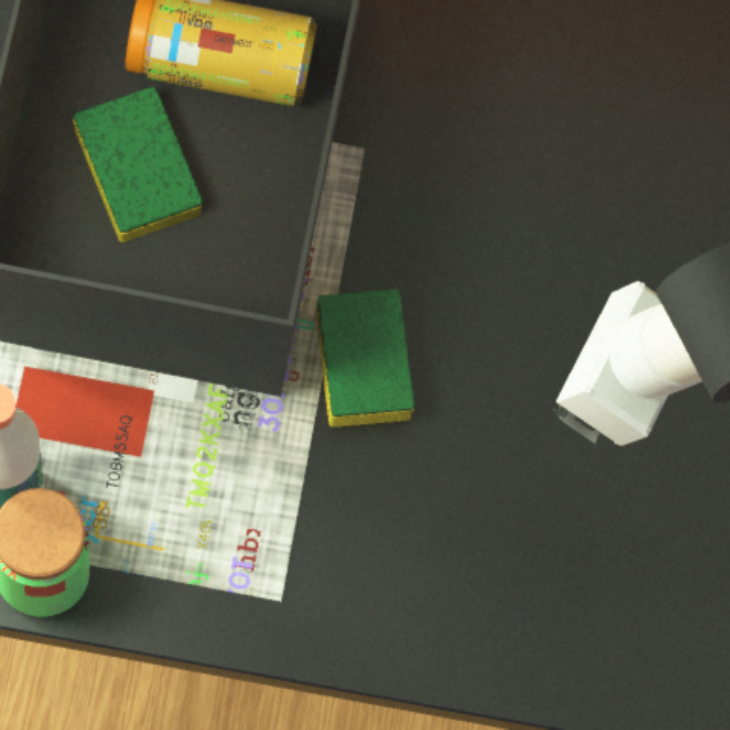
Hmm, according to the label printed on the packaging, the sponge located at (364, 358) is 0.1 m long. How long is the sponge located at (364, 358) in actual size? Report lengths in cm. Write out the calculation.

True size = 10.0 cm (given)
No estimate is needed, so the answer is 10.0 cm.
